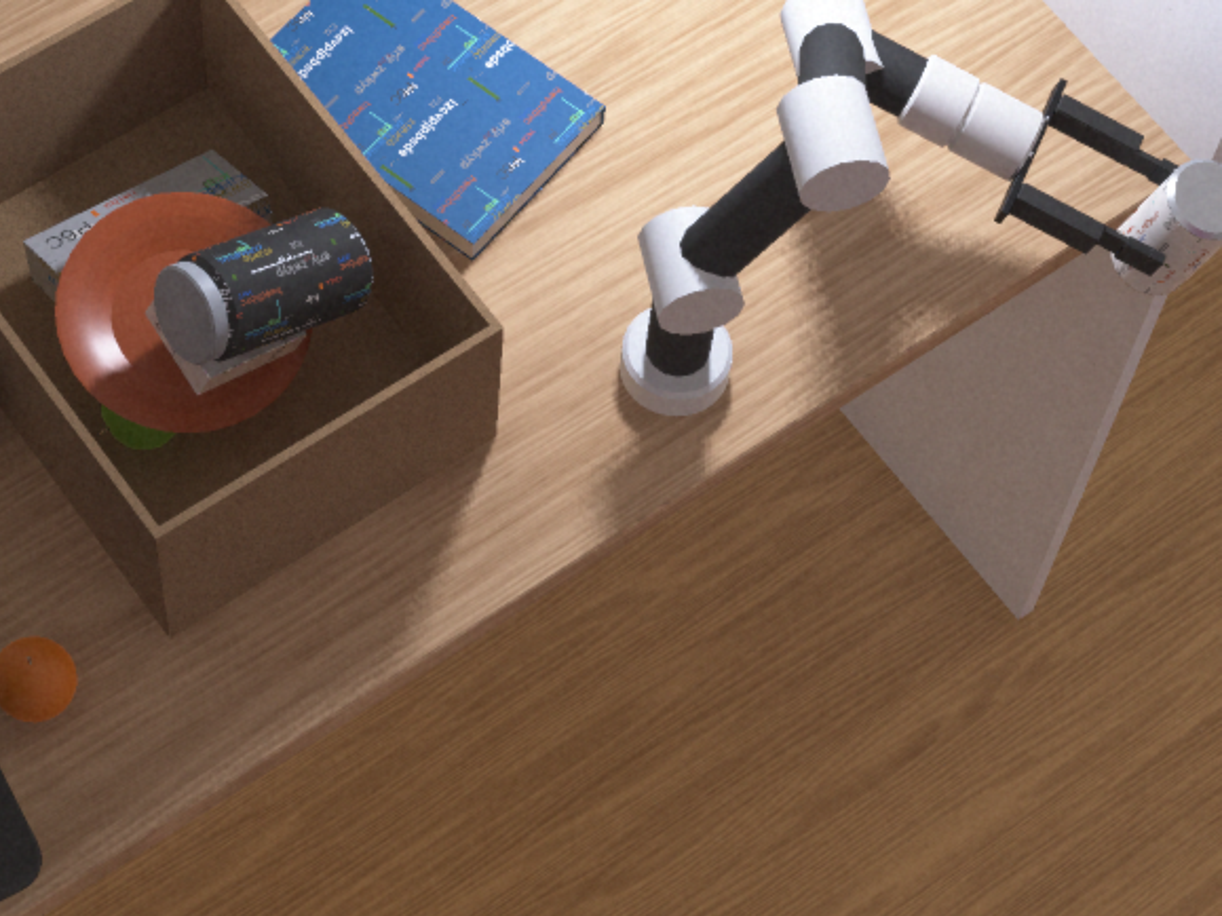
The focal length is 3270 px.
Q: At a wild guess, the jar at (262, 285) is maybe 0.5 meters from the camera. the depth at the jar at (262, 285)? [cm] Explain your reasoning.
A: Physical size ~ 16.0 cm
Edges: (161, 324), (365, 248)
Apparent size = sqrt((365 - 161)**2 + (324 - 248)**2) = 218 px
Distance from the camera = focal length * physical size / apparent size = 3270 * 16.0 / 218 = 240.0 cm
